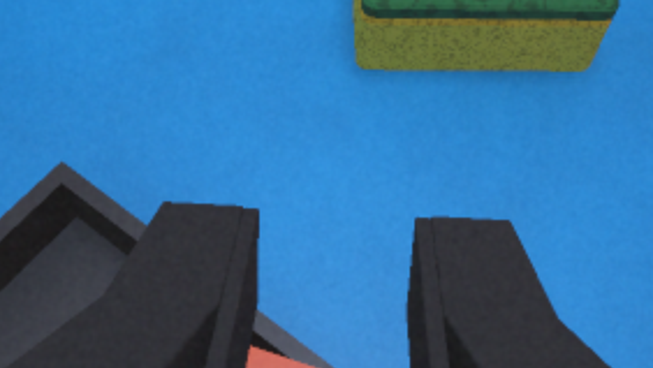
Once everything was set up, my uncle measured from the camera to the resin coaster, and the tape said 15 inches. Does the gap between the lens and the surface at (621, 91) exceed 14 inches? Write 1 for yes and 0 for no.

0

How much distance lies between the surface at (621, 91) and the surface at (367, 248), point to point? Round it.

4 inches.

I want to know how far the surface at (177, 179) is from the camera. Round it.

10 inches.

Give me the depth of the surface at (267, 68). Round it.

11 inches.

